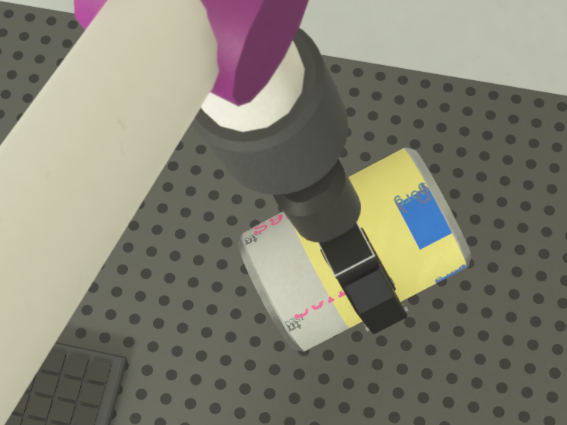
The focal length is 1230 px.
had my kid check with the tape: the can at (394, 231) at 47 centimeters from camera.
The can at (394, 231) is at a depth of 47 centimeters.
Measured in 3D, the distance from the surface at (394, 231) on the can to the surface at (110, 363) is 30.4 centimeters.
